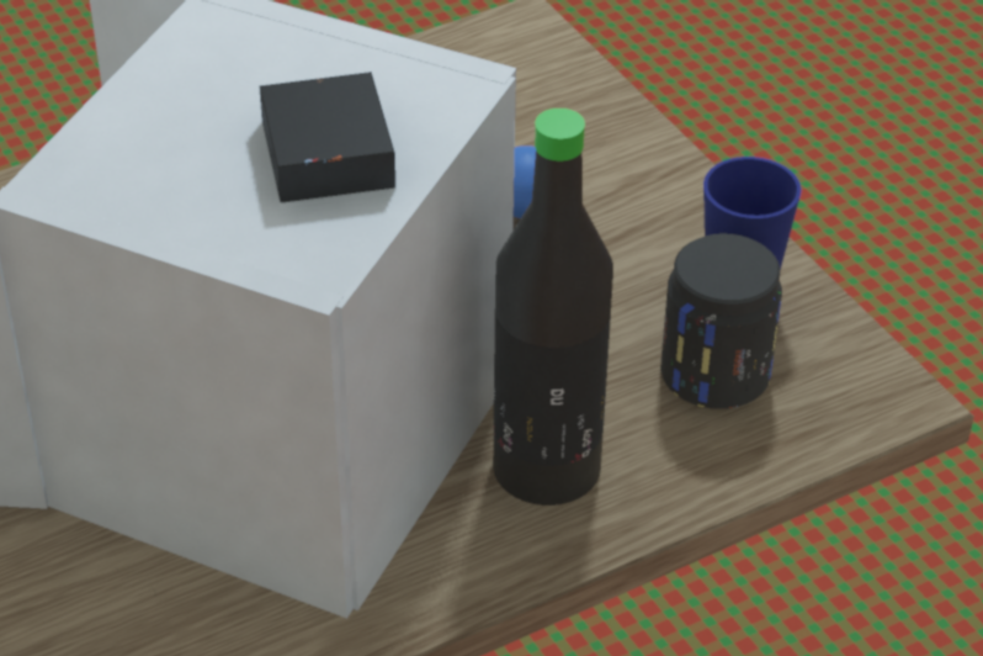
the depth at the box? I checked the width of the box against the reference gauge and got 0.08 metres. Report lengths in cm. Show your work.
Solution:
Actual span = 8.0 cm (as stated)
Edge pixels: (267, 144), (387, 129)
Span in pixels = sqrt((387 - 267)^2 + (144 - 129)^2) = 121 px
Focal length ≈ 2180 px
Distance = focal length * actual span / span in pixels = 2180 * 8.0 / 121 = 144.1 cm
